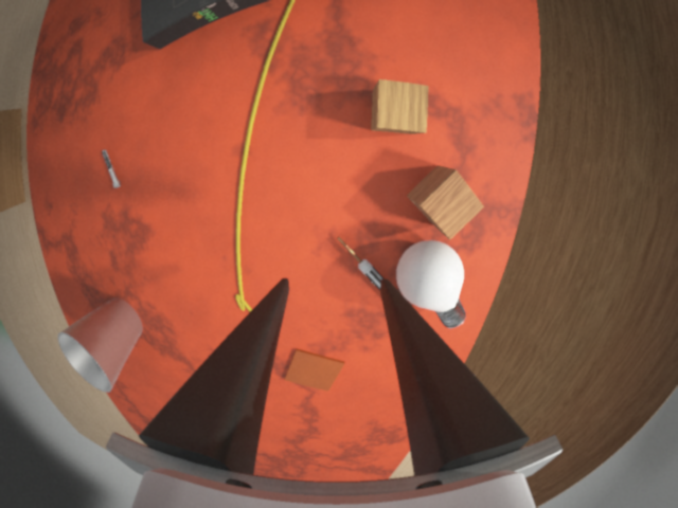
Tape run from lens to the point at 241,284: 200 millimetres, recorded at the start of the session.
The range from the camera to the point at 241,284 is 200 millimetres.
